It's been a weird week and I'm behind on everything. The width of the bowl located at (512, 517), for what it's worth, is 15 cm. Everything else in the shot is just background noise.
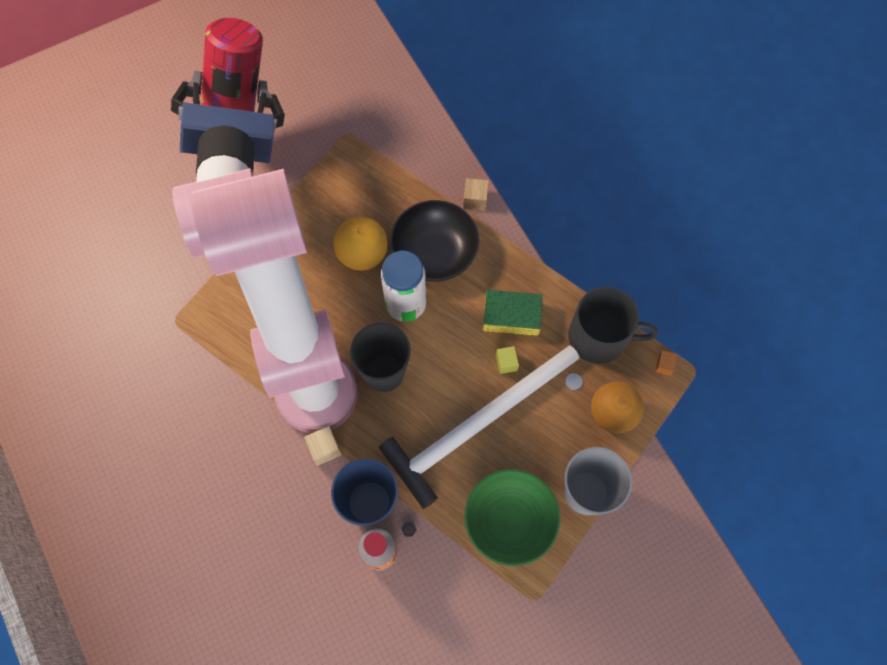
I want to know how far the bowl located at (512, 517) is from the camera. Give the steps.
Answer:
Actual span = 15.0 cm (your figure)
Edges: (464, 517), (560, 517)
Span in the image = 560 - 464 = 96 px
Focal length ≈ 890 px
Depth = focal length * actual span / span in the image = 890 * 15.0 / 96 = 139.1 cm
